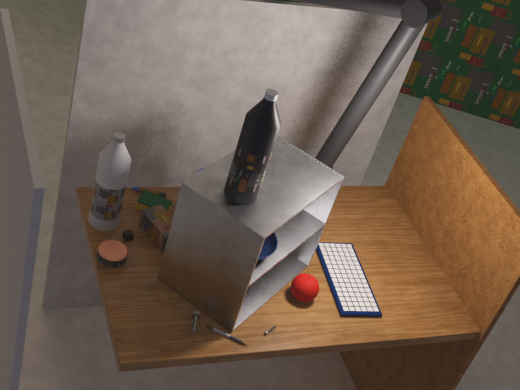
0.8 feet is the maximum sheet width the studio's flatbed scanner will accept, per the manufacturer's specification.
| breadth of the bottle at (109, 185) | 0.3 feet |
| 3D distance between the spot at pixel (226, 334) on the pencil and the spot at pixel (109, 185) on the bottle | 1.7 feet |
